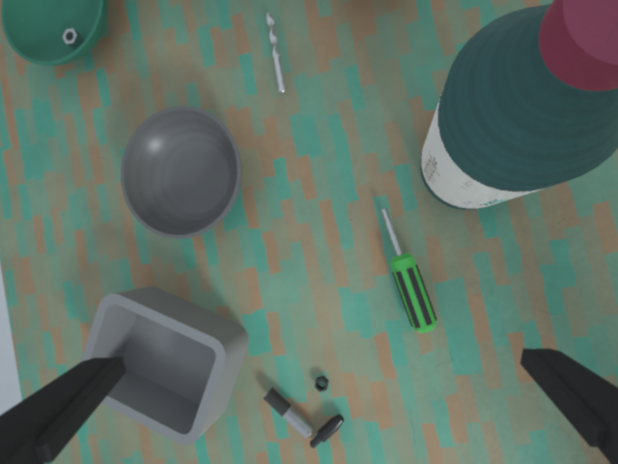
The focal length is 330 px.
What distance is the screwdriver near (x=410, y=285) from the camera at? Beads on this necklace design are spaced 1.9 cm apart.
22.8 cm
